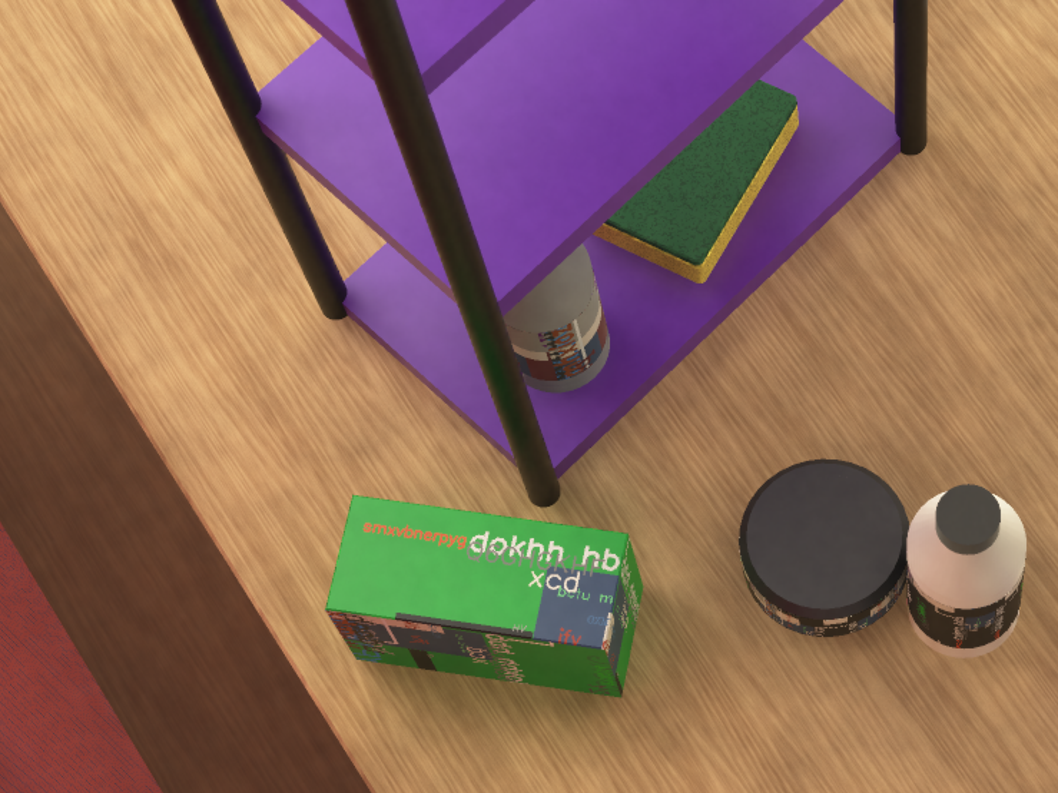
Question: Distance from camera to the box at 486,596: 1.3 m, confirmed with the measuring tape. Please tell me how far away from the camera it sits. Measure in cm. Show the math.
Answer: Depth = 130.0 cm, as given
So the depth is 130.0 cm.
